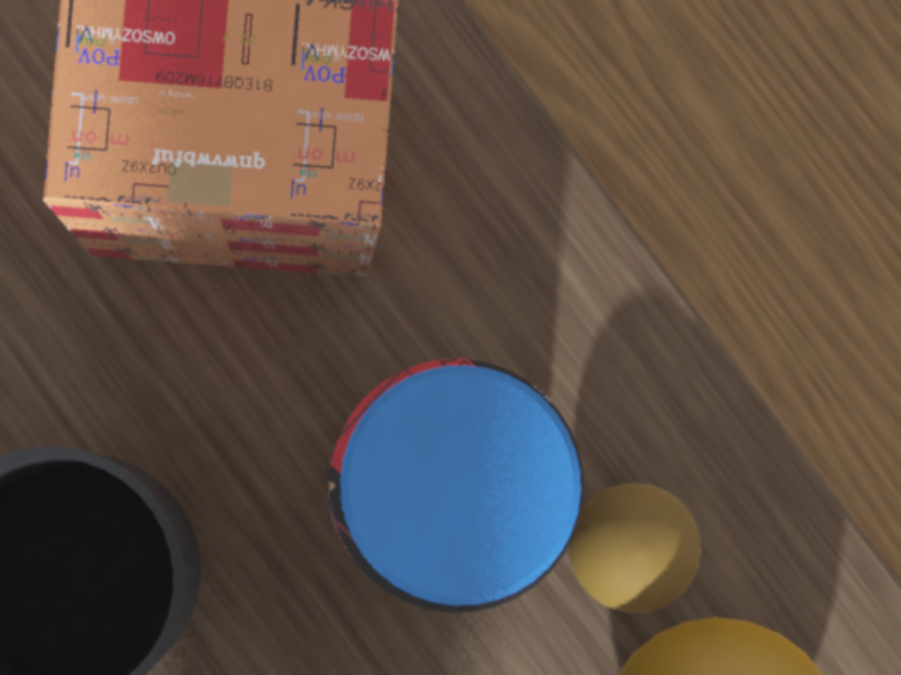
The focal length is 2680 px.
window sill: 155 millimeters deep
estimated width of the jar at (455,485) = 68 millimeters
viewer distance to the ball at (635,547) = 801 millimeters
